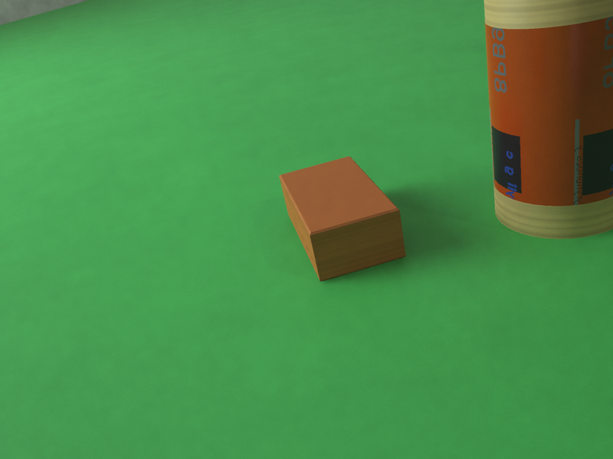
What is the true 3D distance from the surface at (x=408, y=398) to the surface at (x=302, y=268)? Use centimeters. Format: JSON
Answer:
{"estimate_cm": 9.1}
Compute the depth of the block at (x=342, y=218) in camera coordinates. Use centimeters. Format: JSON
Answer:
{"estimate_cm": 23.5}
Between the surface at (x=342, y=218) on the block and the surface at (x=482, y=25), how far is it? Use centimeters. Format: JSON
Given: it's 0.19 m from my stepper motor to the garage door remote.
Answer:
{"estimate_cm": 47.5}
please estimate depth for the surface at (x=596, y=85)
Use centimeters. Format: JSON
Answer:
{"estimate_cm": 20.3}
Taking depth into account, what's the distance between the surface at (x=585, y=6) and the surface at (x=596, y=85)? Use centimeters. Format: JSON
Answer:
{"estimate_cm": 2.8}
